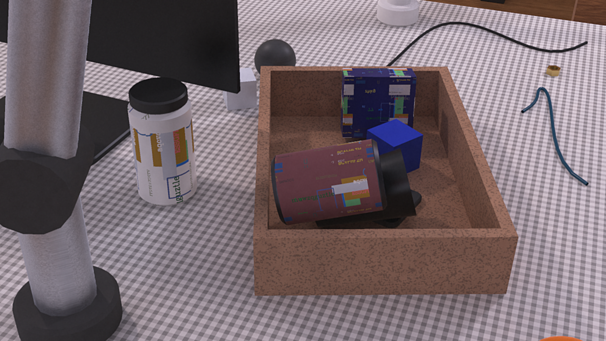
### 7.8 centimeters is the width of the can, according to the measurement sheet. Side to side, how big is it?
7.8 centimeters

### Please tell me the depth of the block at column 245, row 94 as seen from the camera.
around 118.8 centimeters

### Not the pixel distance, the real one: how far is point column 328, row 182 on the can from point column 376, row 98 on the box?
around 30.4 centimeters

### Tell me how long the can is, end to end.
around 11.8 centimeters

